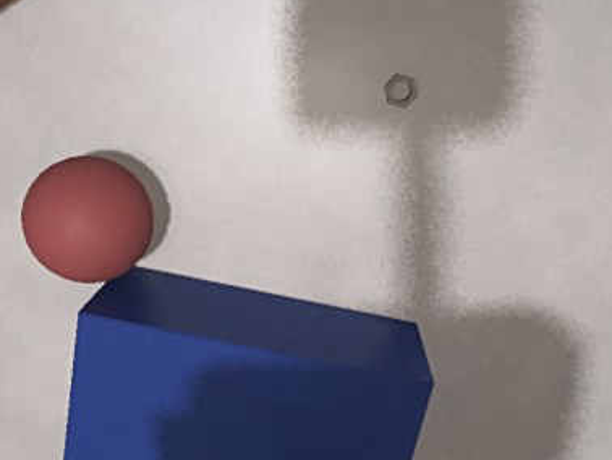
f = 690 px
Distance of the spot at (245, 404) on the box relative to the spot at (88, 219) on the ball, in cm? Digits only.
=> 7.4
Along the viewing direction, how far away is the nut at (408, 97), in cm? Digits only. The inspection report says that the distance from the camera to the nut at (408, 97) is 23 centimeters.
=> 23
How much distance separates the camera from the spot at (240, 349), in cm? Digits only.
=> 20.8
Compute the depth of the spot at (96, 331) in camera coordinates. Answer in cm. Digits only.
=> 20.9
